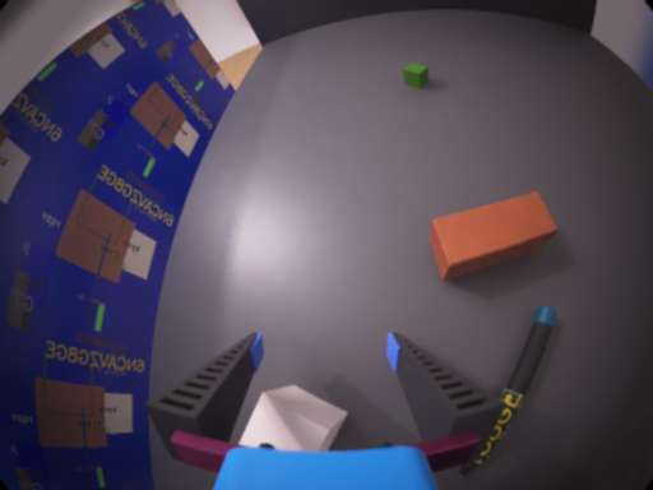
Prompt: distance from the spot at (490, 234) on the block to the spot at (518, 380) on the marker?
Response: about 9.9 cm

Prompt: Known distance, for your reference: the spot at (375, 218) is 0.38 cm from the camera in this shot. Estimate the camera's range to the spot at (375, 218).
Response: I think there's been a mix-up: it looks like 20.2 cm, not 0.38 cm.

